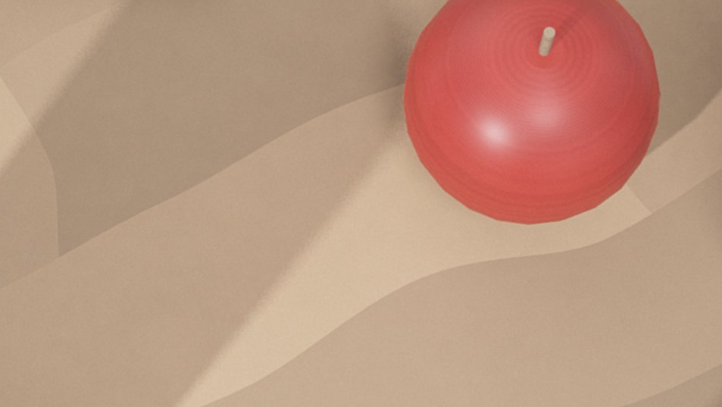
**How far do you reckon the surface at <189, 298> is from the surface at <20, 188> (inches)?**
Roughly 2 in.

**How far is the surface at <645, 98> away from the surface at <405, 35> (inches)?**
Roughly 3 in.

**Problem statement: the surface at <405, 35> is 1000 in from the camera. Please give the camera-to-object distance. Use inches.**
I think there's been a mix-up: it looks like 16 in, not 1000 in.

